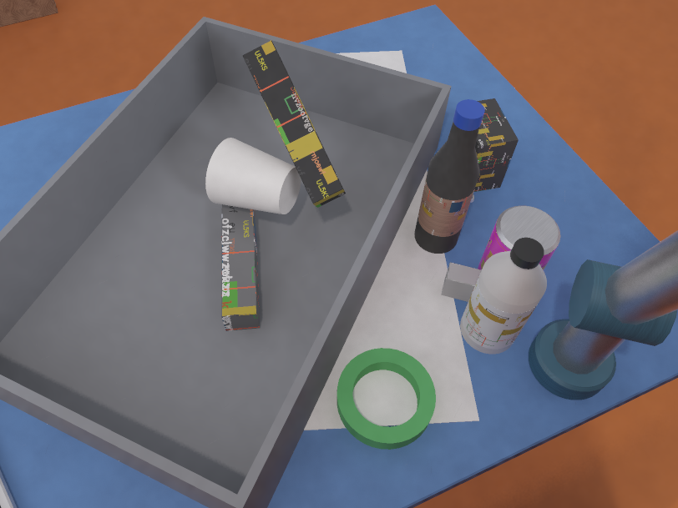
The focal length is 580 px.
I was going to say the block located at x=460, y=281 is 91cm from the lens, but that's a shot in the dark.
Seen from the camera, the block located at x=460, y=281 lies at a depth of 72cm.
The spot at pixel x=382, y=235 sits 69cm from the camera.
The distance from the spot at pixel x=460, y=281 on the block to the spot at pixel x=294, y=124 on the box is 28cm.
